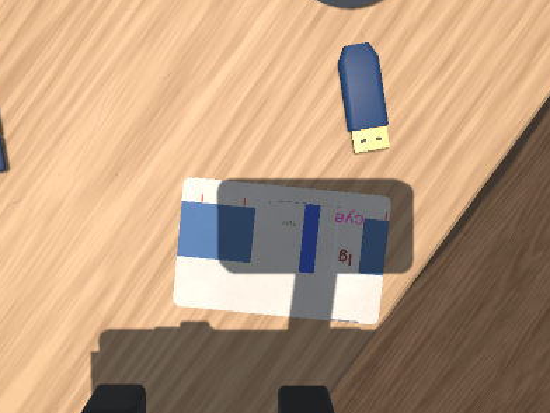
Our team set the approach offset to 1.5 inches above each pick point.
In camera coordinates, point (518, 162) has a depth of 36.4 inches.
